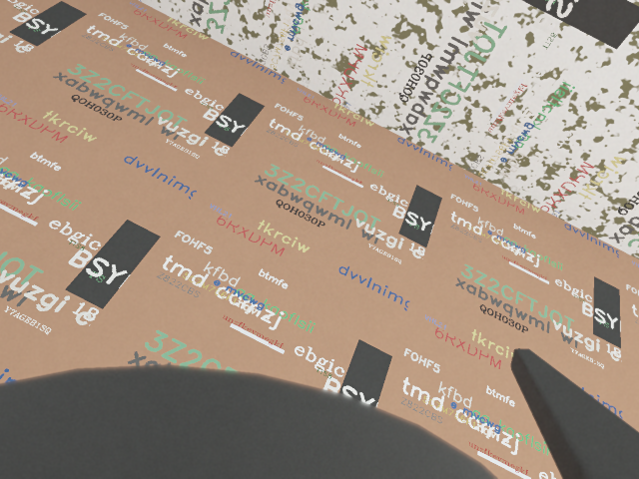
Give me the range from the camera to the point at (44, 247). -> ~34.6 centimeters.
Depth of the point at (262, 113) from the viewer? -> ~48.7 centimeters.
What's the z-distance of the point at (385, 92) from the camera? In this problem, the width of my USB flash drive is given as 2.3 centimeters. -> ~50.6 centimeters.
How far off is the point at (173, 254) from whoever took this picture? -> ~37.3 centimeters.
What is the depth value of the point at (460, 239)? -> ~47.1 centimeters.
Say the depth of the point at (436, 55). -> ~46.8 centimeters.
